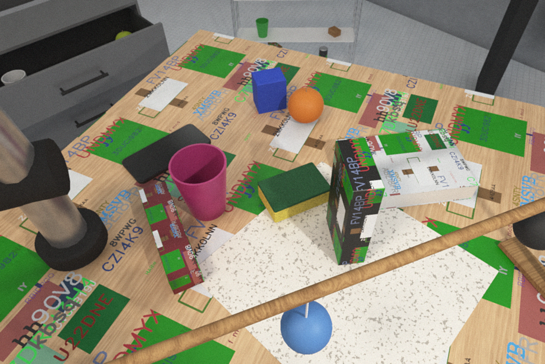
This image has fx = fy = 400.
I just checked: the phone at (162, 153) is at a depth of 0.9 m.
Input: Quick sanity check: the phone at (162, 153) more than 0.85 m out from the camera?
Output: yes
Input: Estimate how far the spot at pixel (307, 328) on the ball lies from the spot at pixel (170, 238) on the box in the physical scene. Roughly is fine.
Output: 0.42 m
